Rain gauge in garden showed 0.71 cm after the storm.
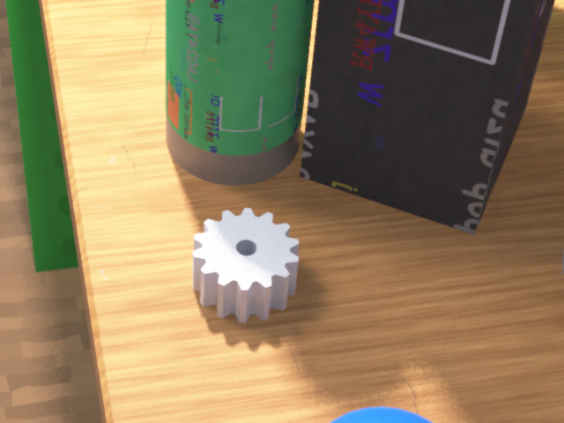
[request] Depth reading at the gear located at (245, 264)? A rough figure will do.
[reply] I'd estimate 43 cm.
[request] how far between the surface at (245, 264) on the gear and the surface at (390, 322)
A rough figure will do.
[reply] That's roughly 5 cm.
